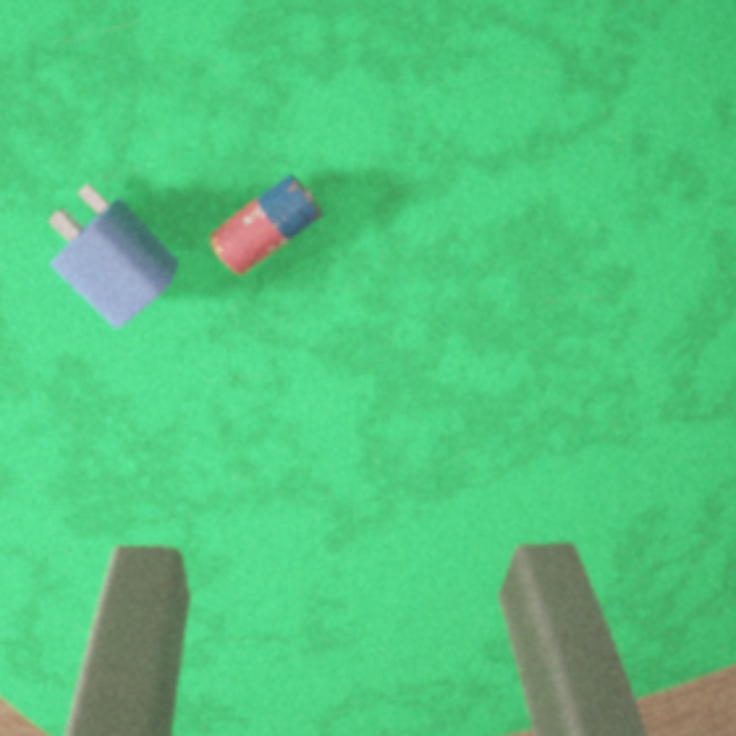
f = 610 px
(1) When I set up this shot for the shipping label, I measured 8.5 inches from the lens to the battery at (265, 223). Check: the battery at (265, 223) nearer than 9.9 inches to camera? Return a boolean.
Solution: True
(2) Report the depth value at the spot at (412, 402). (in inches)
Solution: 11.4 inches
